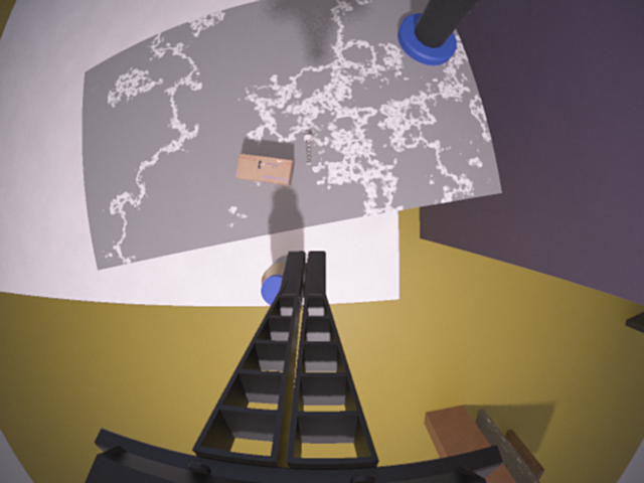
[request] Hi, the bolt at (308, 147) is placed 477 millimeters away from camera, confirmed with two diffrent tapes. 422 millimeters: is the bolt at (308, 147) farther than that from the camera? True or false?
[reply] true
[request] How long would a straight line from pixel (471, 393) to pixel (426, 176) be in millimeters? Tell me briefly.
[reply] In the real scene, pixel (471, 393) and pixel (426, 176) are separated by 2091 millimeters, point to point.
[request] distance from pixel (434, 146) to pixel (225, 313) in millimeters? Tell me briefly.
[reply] A straight line from pixel (434, 146) to pixel (225, 313) would be 1652 millimeters long.
